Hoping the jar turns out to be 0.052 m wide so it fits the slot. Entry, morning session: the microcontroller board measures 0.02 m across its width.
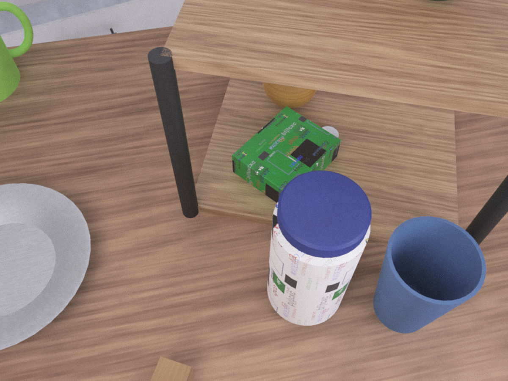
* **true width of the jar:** 0.065 m
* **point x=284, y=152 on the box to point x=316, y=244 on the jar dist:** 0.193 m
